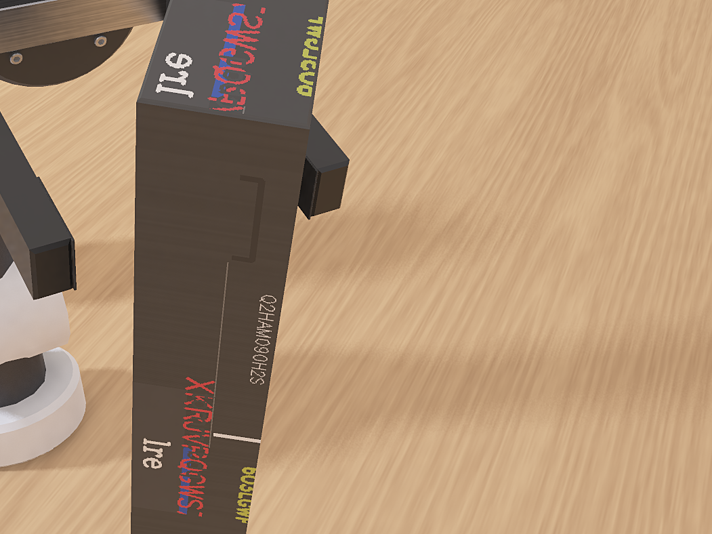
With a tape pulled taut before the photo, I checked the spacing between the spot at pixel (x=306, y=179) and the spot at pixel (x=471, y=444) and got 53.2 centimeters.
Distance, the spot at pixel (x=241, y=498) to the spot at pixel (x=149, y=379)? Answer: 7.9 centimeters.
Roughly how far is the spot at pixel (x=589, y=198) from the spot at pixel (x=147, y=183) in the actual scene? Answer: 105 centimeters.
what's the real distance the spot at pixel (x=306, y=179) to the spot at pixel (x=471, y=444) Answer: 53.2 centimeters.
